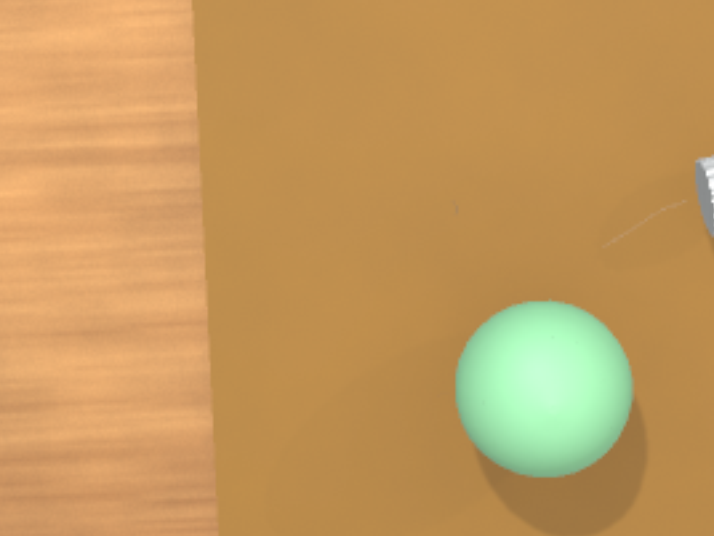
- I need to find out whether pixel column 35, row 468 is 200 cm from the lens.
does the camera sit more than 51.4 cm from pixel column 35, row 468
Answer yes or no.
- no
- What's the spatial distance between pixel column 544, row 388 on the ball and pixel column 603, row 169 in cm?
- Pixel column 544, row 388 on the ball and pixel column 603, row 169 are 6.5 cm apart.
